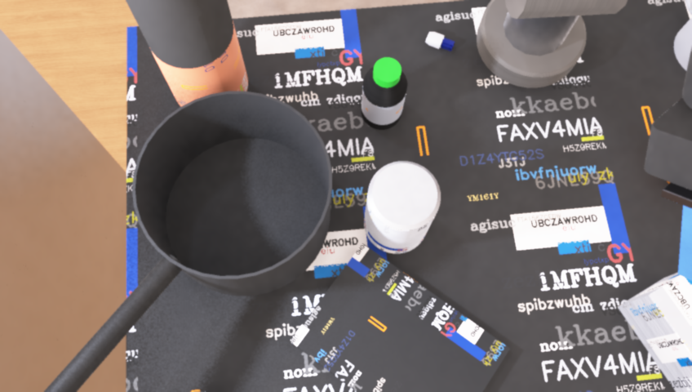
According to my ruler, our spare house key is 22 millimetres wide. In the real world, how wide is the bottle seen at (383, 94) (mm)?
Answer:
49 millimetres
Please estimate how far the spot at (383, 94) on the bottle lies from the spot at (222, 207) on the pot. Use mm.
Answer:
228 millimetres
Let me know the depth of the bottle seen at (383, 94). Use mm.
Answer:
725 millimetres
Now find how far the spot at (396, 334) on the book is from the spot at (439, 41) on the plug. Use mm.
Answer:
370 millimetres
